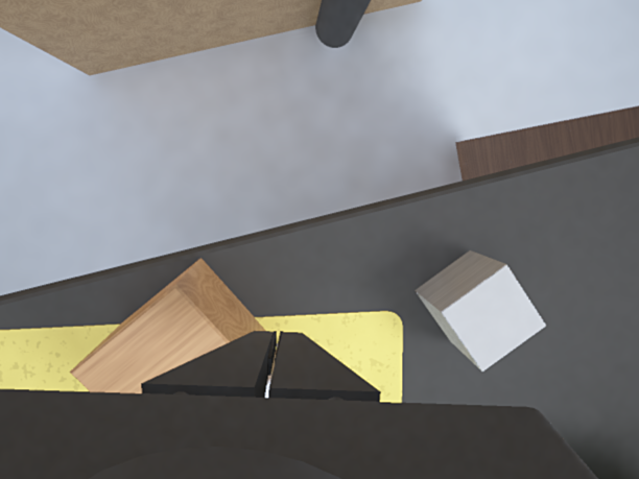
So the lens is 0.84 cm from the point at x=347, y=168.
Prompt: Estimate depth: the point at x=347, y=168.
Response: 0.84 cm can't be right. It looks like about 100.5 cm.

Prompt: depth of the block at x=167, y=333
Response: 16.6 cm

